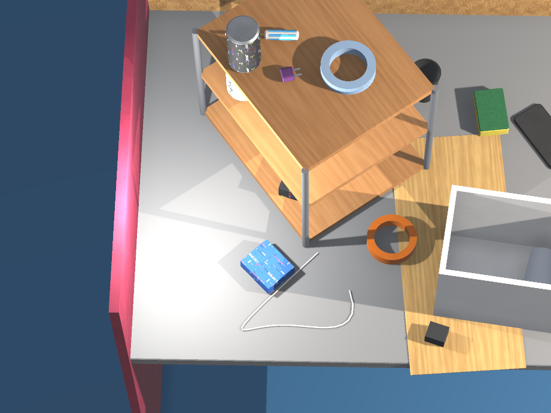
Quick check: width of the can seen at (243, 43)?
Somewhere near 6 centimetres.
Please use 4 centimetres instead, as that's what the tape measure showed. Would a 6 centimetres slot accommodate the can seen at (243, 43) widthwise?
yes
